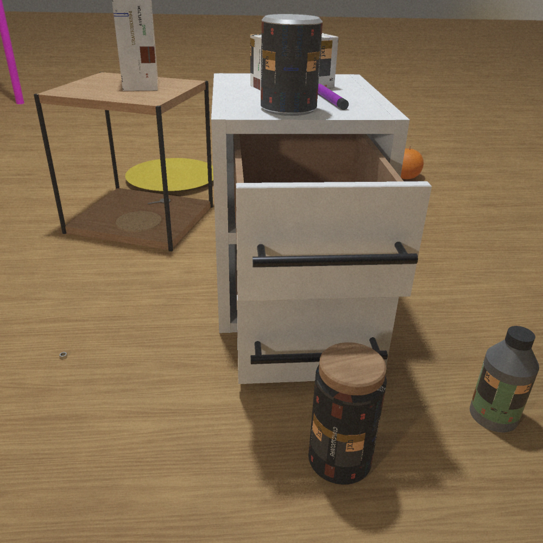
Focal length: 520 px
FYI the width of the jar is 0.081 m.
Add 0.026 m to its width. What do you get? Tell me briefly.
Going by the figure you gave, it's 0.107 m.
